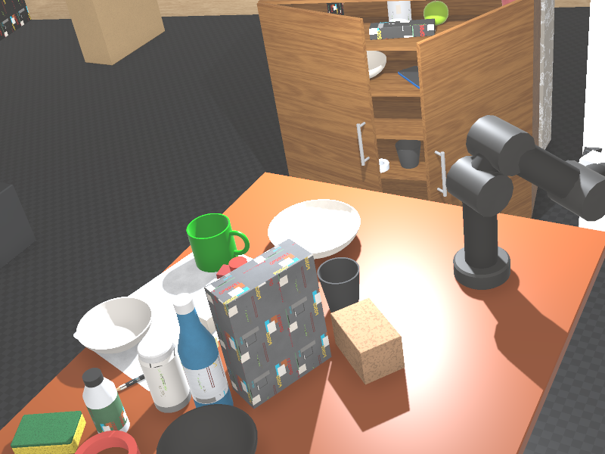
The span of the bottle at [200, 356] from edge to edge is 6 cm.
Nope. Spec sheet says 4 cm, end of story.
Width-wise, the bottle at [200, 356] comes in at 4 cm.
